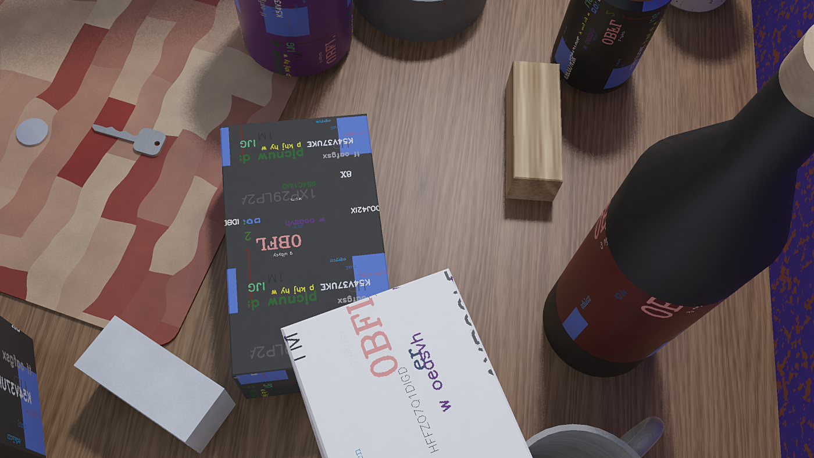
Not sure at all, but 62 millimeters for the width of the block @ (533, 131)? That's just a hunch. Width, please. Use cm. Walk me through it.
Depth ≈ 56.2 cm
Edges: (506, 131), (561, 131)
Size in the image = 561 - 506 = 55 px
Focal length ≈ 800 px
Physical size = depth * size in the image / focal length = 56.2 * 55 / 800 = 3.9 cm
